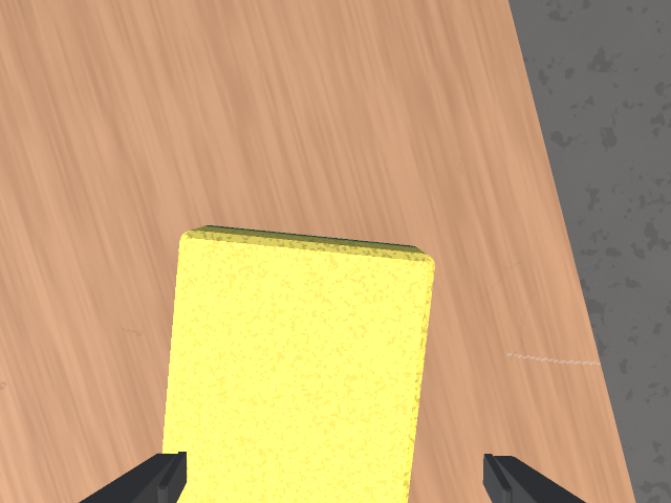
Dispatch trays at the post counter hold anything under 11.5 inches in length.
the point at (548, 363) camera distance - 8.5 inches
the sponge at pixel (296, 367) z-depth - 7.3 inches
